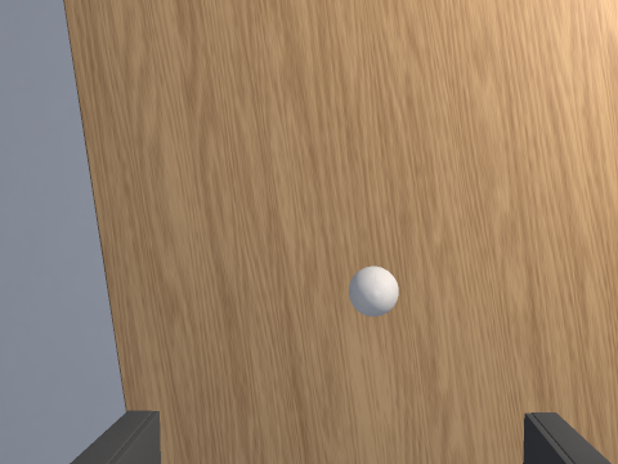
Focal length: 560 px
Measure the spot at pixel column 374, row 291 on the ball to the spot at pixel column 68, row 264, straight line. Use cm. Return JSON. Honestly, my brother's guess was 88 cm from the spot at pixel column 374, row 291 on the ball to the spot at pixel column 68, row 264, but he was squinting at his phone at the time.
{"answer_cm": 119.1}

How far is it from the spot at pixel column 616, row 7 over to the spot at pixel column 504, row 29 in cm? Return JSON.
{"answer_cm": 9.2}

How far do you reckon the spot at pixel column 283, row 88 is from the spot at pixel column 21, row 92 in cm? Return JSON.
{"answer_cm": 119.9}

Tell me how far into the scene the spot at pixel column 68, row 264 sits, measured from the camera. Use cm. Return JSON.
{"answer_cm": 142.7}

